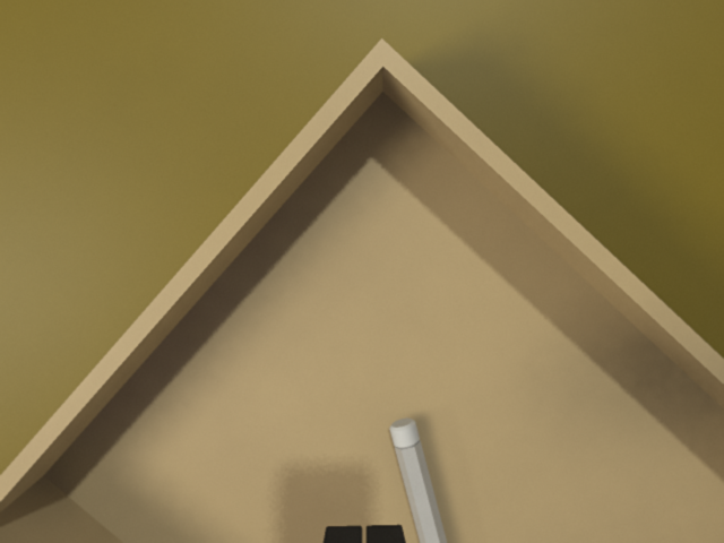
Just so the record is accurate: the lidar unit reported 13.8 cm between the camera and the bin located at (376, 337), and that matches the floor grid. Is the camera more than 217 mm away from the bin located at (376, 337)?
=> no
